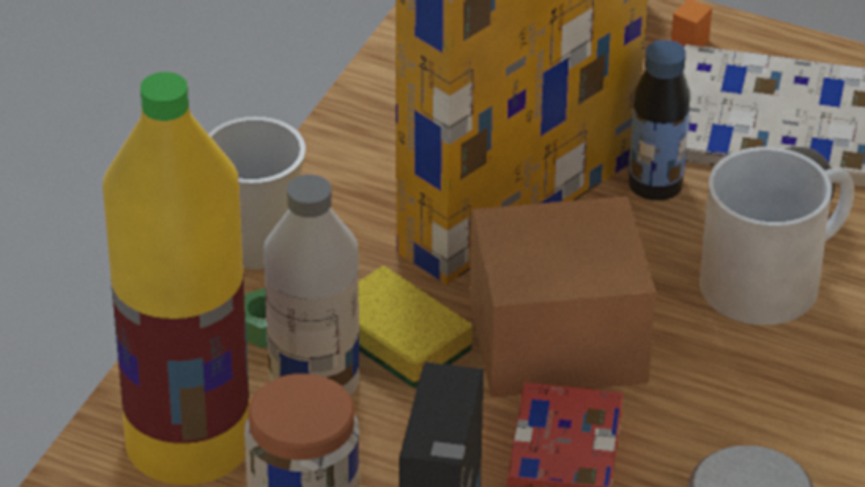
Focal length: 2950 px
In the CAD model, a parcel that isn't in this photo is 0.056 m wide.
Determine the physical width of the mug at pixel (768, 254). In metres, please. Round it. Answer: 0.1 m
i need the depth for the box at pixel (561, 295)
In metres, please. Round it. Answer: 2 m
